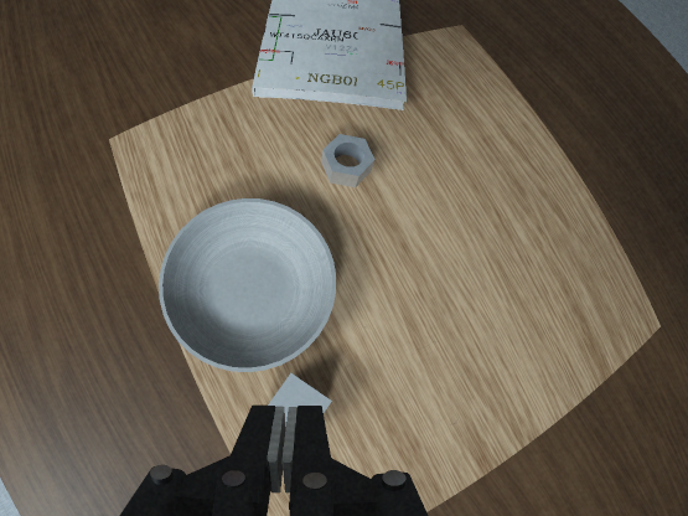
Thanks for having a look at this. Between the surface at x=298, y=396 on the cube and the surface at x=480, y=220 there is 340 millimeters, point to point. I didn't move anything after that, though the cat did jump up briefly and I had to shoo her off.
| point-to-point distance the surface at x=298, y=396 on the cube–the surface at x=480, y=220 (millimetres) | 340 |
